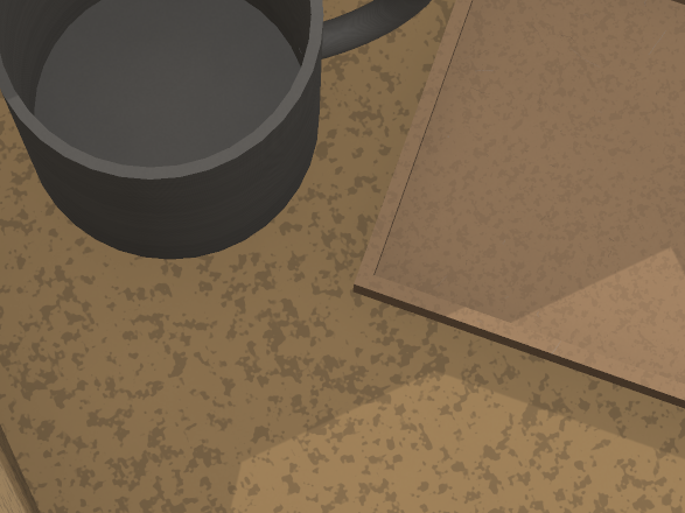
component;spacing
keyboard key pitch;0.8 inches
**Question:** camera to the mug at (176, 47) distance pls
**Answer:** 28 inches.

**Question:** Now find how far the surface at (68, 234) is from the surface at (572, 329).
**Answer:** 5.6 inches.

